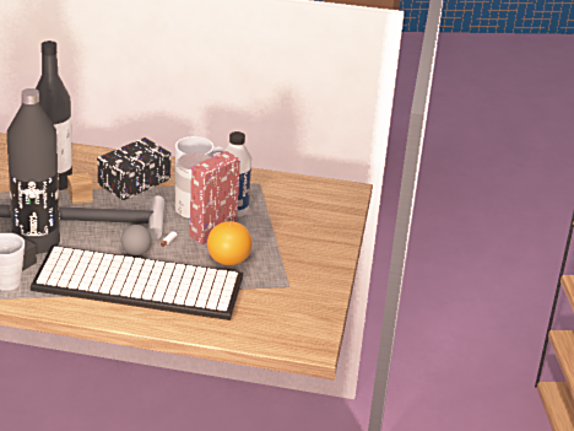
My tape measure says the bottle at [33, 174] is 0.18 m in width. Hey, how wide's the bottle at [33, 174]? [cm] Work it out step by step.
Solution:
Physical size = 18.0 cm, as given
No estimate is needed, so the answer is 18.0 cm.
